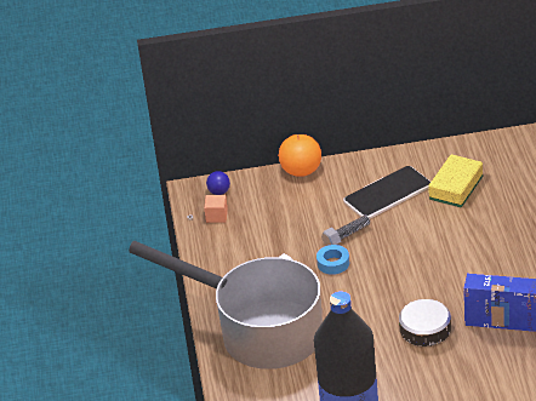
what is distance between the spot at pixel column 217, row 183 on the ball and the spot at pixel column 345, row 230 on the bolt Taking depth into account, the spot at pixel column 217, row 183 on the ball and the spot at pixel column 345, row 230 on the bolt are 26 centimetres apart.
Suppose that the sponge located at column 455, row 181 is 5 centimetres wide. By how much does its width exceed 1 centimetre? That comes to 4 centimetres.
